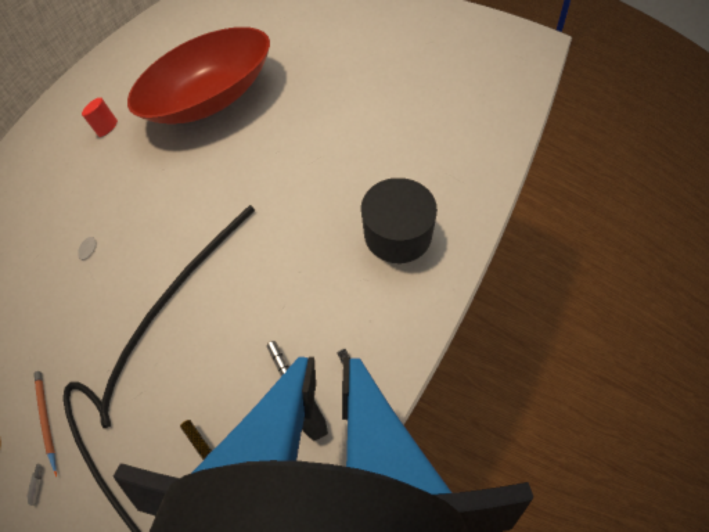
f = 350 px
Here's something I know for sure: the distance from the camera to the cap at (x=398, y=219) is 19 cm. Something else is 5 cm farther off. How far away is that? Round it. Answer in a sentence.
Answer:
It works out to 24 cm.
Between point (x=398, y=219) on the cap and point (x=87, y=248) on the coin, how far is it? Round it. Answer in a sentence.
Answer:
I get 25 cm.
